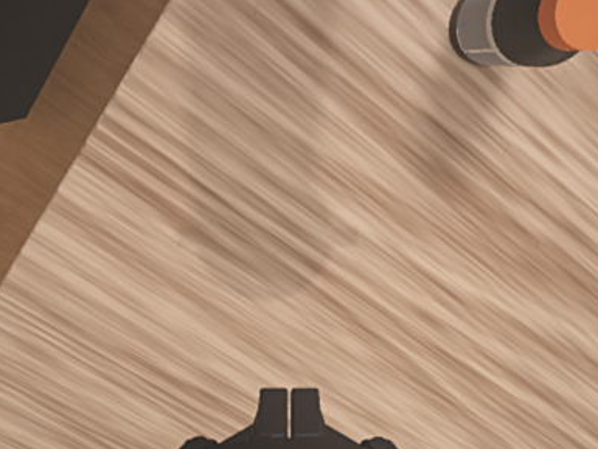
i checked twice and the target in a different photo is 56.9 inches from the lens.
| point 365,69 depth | 11.2 inches |
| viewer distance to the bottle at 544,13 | 7.3 inches |
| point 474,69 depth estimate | 11.2 inches |
